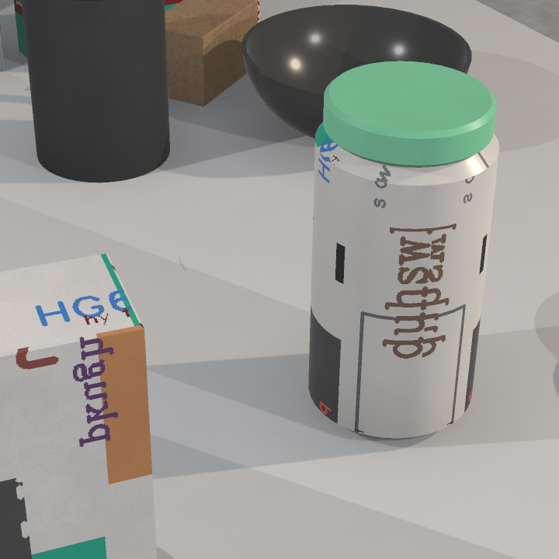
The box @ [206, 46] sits 81.4 cm from the camera.
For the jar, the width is 7 cm.
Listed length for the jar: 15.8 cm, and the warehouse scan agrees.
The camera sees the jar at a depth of 51.3 cm.
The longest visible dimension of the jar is 15.8 cm.
